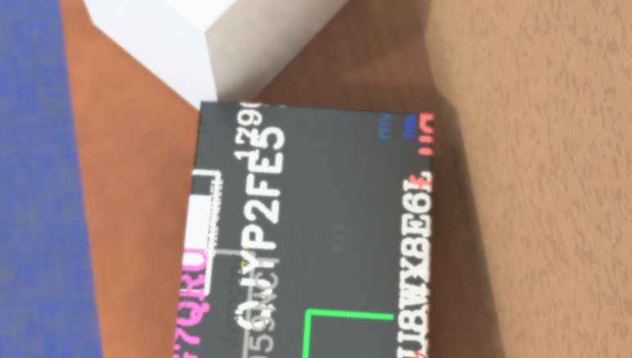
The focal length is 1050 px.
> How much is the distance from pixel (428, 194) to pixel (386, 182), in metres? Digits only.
0.012
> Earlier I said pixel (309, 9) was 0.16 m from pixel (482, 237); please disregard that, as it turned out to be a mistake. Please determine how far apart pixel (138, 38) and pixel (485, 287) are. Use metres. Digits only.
0.131
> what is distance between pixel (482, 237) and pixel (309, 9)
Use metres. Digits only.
0.089
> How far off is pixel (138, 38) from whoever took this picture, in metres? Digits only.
0.326
